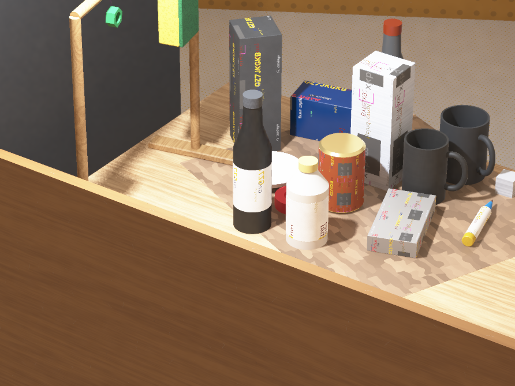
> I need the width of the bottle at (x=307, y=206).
6 cm
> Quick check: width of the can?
7 cm
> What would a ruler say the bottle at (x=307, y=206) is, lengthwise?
15 cm
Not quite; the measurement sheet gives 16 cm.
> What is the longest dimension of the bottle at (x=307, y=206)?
16 cm
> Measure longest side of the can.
14 cm
